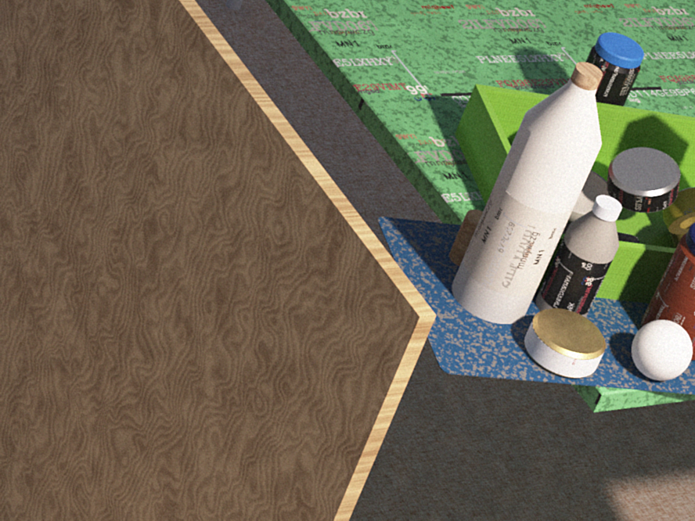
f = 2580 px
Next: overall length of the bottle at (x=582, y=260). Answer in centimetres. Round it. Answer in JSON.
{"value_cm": 14}
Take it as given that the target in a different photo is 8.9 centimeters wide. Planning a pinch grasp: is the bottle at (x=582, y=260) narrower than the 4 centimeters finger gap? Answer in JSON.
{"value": false}
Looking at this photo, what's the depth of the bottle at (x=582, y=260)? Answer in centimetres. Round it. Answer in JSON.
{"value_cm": 283}
